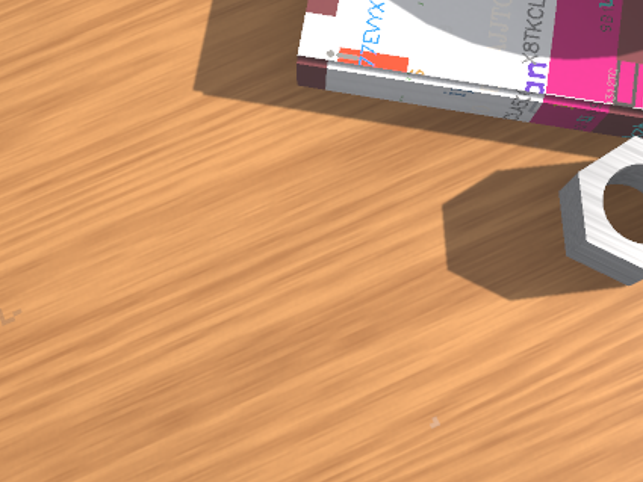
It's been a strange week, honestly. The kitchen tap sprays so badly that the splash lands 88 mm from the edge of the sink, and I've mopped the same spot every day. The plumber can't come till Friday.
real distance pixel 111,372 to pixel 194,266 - 22 mm.
